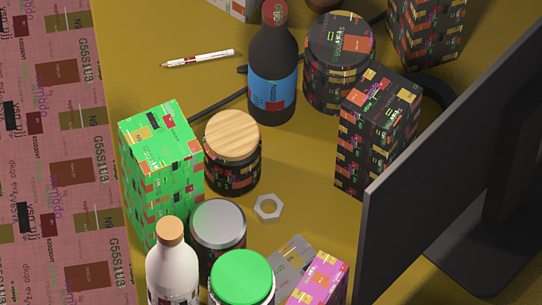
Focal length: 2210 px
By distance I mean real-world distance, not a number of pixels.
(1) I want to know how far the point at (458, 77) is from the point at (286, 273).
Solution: roughly 35 cm
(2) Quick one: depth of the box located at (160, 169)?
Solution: roughly 245 cm
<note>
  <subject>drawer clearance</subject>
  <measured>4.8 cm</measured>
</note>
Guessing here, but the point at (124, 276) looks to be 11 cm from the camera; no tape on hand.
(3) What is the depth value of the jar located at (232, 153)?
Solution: roughly 260 cm
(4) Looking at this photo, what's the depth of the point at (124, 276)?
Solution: roughly 366 cm
